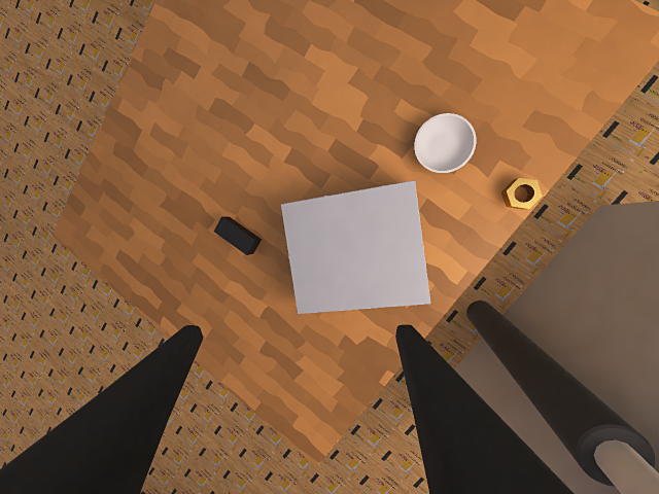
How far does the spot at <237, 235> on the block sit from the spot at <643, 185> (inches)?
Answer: ~46.9 inches
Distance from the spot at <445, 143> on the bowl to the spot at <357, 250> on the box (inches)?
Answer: ~8.1 inches
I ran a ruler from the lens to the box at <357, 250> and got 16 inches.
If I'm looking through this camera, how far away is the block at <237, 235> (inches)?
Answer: ~19.5 inches
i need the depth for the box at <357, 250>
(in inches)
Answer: 16 inches
